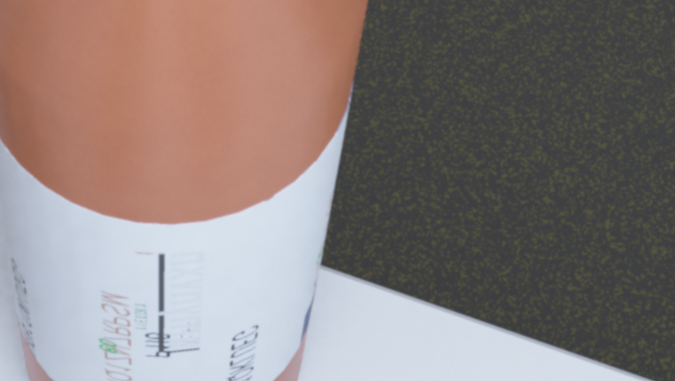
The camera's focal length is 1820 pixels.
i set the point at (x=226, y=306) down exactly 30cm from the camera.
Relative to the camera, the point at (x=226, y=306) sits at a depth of 30cm.
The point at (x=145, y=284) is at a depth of 29cm.
